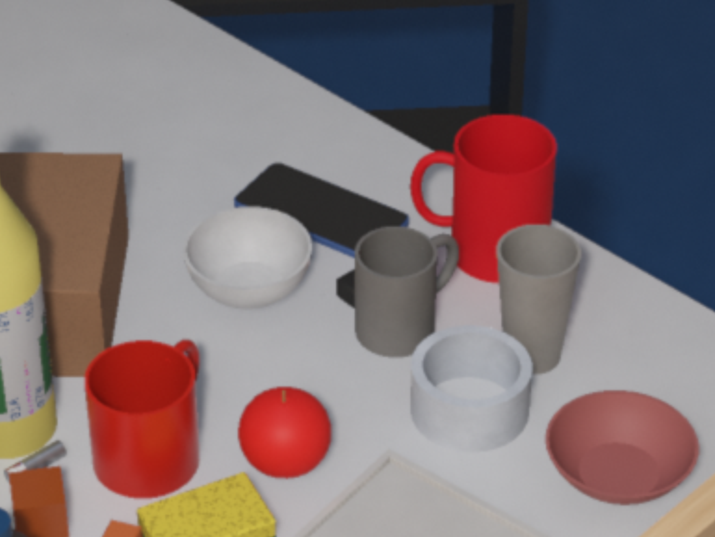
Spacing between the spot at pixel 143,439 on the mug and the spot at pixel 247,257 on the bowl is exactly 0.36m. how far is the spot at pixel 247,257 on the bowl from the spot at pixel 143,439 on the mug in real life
0.36m.

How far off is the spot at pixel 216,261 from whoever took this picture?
2.45m.

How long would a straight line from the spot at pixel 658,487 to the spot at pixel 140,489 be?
0.49m.

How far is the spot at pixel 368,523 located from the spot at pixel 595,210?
2.29m.

